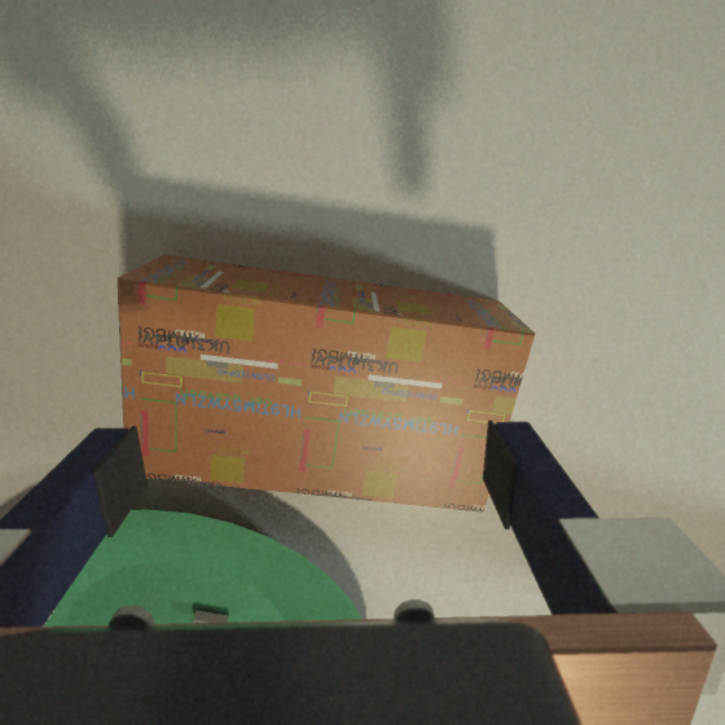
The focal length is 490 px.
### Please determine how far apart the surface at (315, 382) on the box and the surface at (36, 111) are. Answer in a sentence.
It comes to 13.8 cm.

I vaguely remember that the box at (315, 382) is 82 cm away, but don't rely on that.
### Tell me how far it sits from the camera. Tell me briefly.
Estimated at 16.7 cm.

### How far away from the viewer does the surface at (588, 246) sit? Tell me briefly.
Looks like 19.6 cm.

